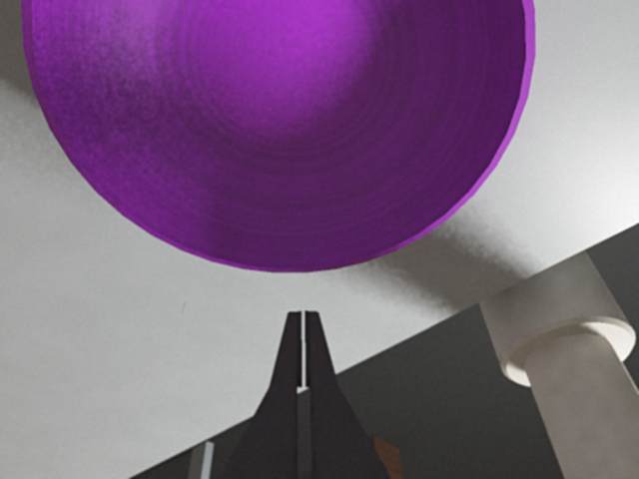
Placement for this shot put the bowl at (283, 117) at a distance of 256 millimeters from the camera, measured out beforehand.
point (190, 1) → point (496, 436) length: 3020 millimeters
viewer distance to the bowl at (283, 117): 256 millimeters
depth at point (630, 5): 224 millimeters
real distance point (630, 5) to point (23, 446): 699 millimeters
